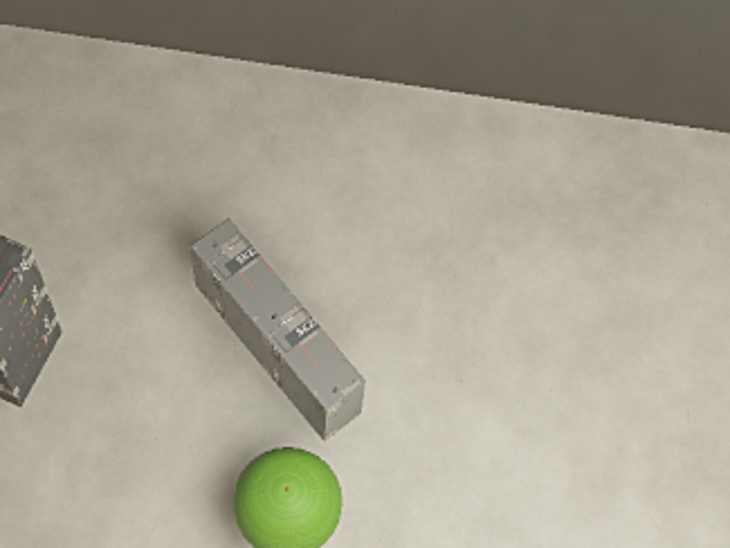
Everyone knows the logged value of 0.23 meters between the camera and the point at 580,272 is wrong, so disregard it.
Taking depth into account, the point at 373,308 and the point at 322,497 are 0.19 meters apart.
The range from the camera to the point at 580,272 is 1.45 meters.
